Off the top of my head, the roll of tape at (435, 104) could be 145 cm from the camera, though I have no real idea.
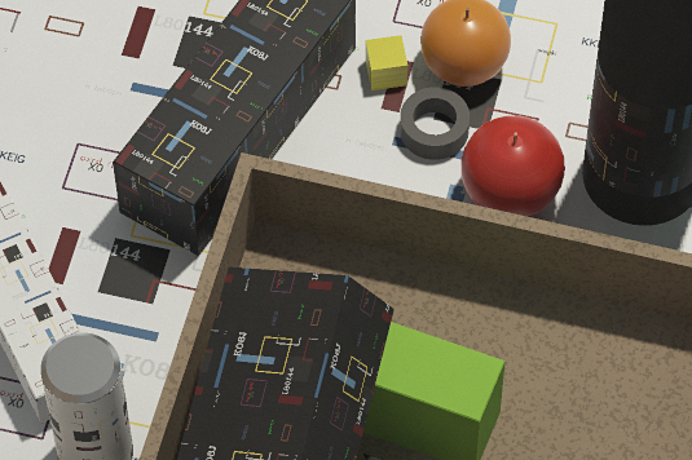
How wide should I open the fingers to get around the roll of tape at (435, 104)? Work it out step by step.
Distance ≈ 214.3 cm
Edges: (400, 123), (468, 123)
Size in the image = 468 - 400 = 68 px
Focal length ≈ 2920 px
True size = distance · size in the image / focal length = 214.3 · 68 / 2920 = 5.0 cm
